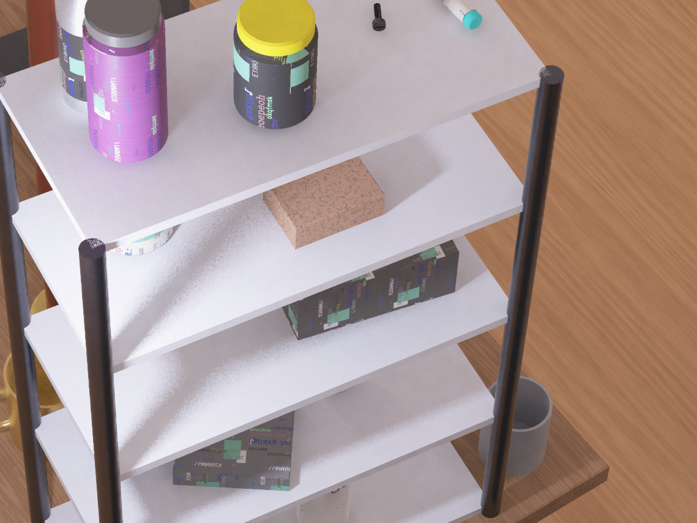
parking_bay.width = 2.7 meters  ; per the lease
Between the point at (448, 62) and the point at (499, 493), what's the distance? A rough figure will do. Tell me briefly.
That's roughly 0.6 meters.
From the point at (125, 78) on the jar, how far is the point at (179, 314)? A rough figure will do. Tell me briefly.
My estimate is 0.3 meters.
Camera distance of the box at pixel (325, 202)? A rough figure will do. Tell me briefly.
2.3 meters from the camera.
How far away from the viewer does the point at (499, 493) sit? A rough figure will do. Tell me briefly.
It's roughly 2.7 meters from the lens.
